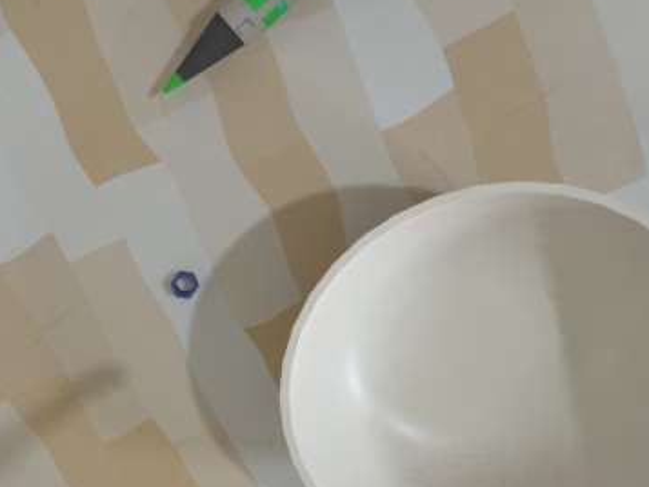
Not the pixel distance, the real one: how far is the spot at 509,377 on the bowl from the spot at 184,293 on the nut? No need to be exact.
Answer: 13 centimeters
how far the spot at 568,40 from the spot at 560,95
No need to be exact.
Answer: 2 centimeters
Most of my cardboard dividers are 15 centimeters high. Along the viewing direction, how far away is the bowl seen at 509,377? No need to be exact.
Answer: 24 centimeters
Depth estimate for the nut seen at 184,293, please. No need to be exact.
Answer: 23 centimeters
